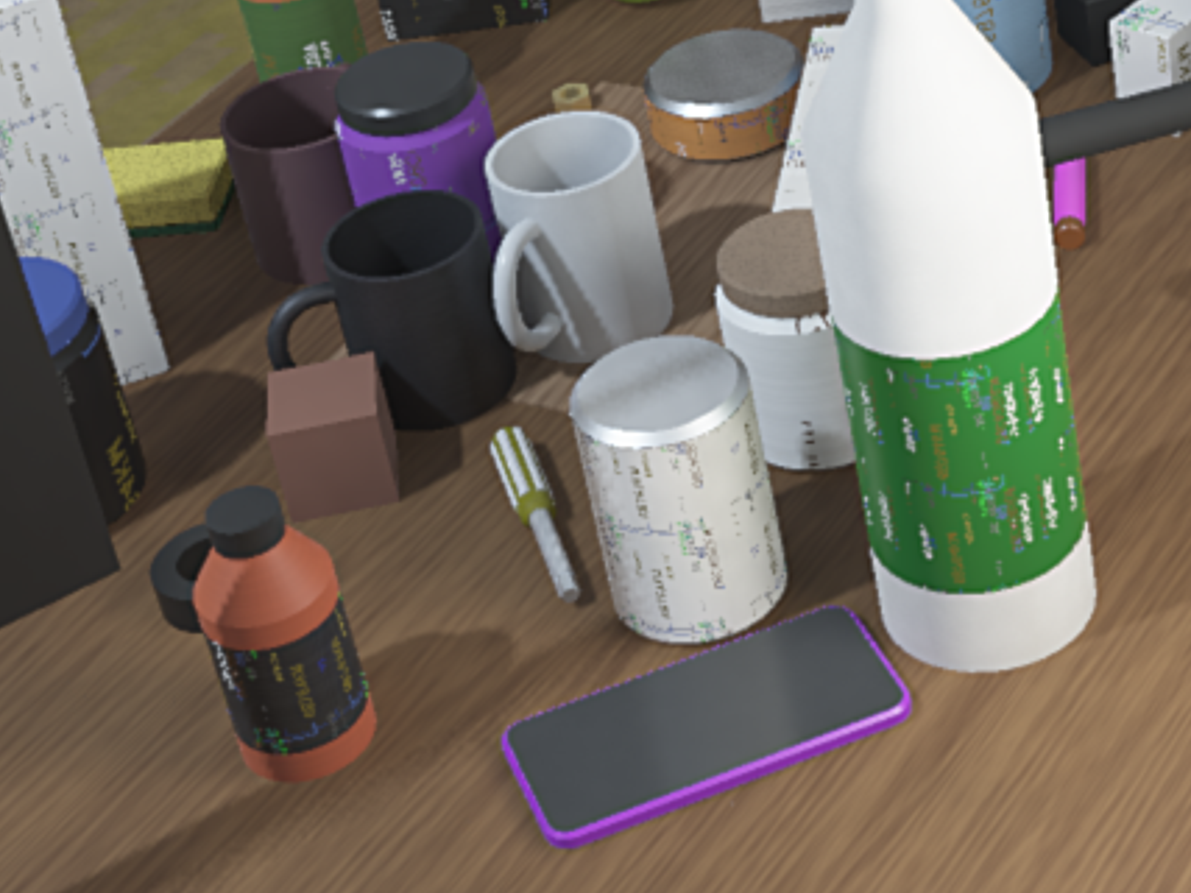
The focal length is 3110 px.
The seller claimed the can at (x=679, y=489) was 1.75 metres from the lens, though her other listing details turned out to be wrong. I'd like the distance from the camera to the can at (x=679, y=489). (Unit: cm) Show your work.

Real size ≈ 7.1 cm
Opposite edges: (593, 507), (765, 473)
Size in pixels = √((765 − 593)² + (507 − 473)²) = 175 px
Depth = focal length × real size ÷ size in pixels = 3110 × 7.1 ÷ 175 = 126.2 cm
